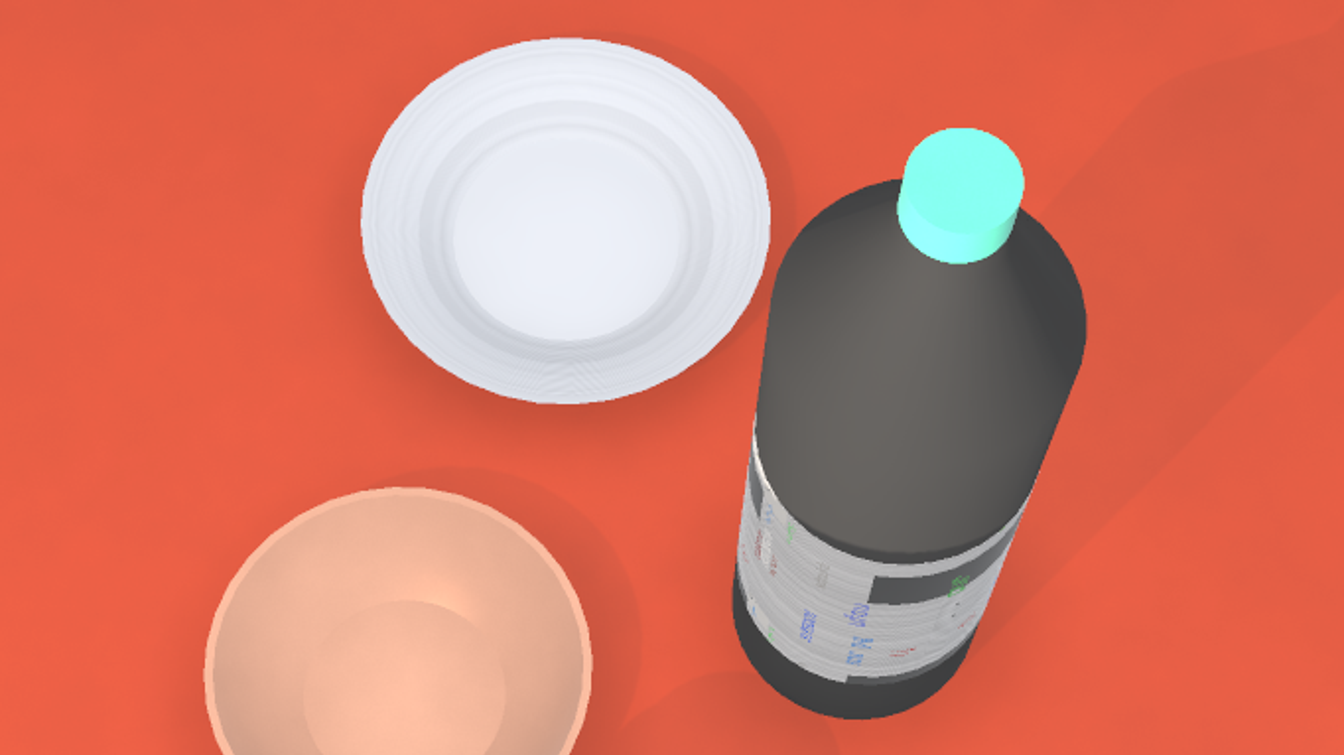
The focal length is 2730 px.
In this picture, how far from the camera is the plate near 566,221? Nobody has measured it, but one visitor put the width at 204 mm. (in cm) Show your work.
Physical span ≈ 15.0 cm
Edges: (361, 220), (769, 220)
Apparent span = 769 - 361 = 408 px
Distance = focal length * physical span / apparent span = 2730 * 15.0 / 408 = 100.4 cm
